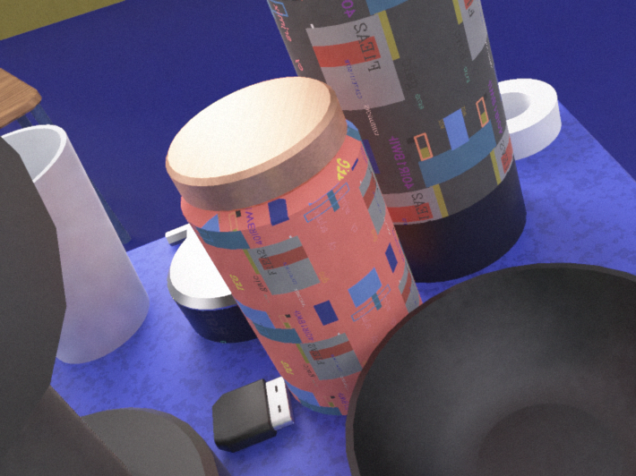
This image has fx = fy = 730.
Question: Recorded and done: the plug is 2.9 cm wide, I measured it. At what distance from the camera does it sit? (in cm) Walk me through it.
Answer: Physical size = 2.9 cm (given)
Opposite edges: (213, 429), (290, 399)
Size in pixels = sqrt((290 - 213)^2 + (429 - 399)^2) = 83 px
Depth = focal length * physical size / size in pixels = 730 * 2.9 / 83 = 25.5 cm
